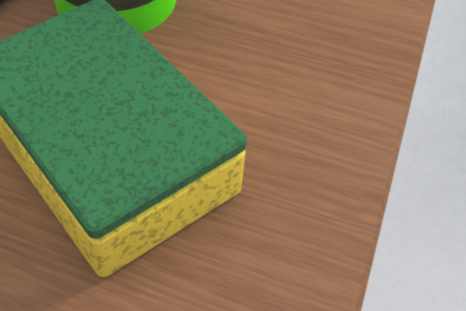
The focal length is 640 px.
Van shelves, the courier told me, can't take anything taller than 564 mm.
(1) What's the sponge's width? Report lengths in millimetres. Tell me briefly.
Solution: Measured across, the sponge comes to 64 millimetres.
